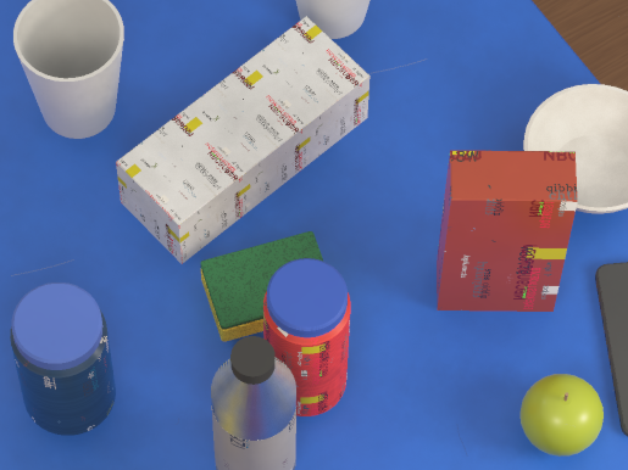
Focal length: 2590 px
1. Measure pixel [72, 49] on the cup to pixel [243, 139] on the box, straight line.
Approximately 0.17 meters.
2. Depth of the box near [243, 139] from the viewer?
Approximately 1.95 meters.
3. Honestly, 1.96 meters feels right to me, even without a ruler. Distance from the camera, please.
Approximately 1.95 meters.
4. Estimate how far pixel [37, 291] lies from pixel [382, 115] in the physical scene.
Approximately 0.36 meters.
